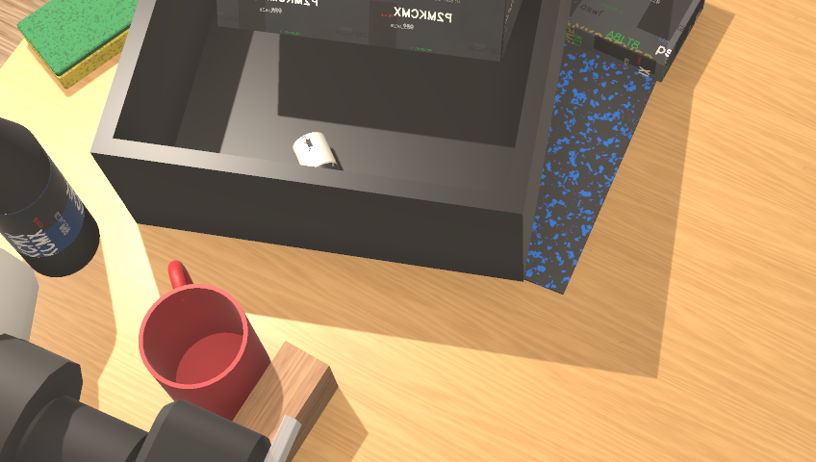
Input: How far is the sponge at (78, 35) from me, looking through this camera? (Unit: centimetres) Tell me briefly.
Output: The depth is 106.2 centimeters.
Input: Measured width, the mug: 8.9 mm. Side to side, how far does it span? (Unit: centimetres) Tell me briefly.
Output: 8.9 mm can't be right. It looks like about 8.9 centimeters.
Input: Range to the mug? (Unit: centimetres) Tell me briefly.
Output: It's about 97 centimeters away.
